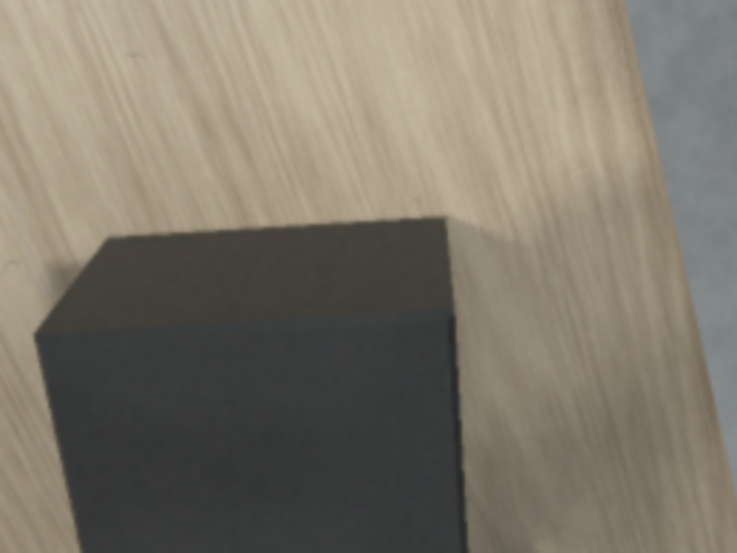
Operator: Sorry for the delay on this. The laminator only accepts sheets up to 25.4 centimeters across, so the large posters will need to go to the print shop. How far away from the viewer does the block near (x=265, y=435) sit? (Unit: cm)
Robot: 12.5 centimeters.
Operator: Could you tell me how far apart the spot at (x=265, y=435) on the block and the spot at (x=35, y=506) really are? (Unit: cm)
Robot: 6.6 centimeters.
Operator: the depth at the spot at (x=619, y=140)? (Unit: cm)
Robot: 14 centimeters.
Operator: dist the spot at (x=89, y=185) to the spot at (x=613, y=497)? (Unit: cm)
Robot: 10.1 centimeters.
